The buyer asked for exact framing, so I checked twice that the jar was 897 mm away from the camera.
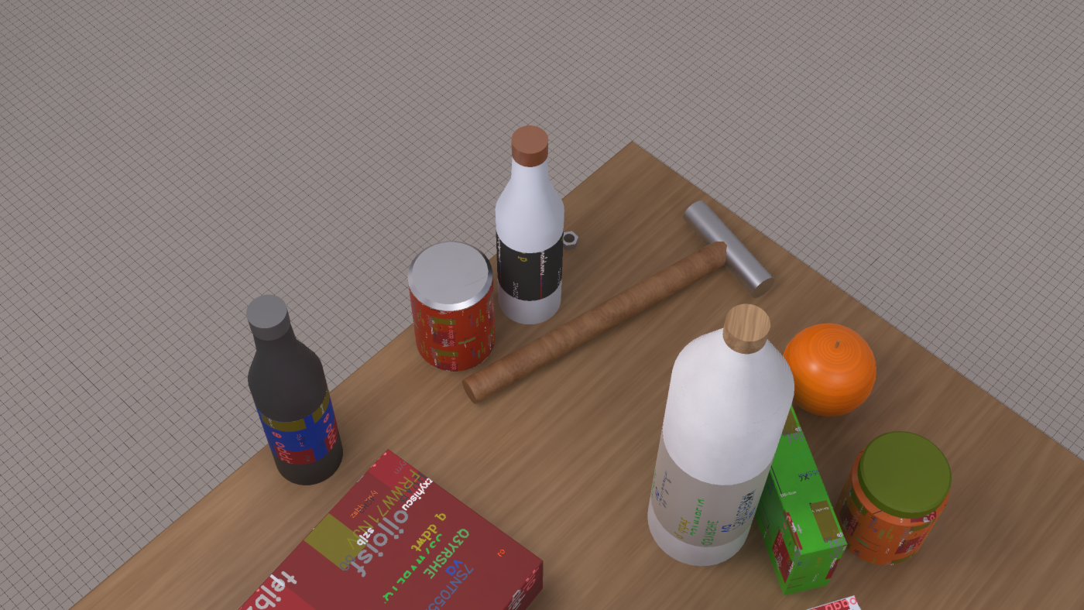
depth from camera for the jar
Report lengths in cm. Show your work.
Depth = 89.7 cm (given)
No estimate is needed, so the answer is 89.7 cm.
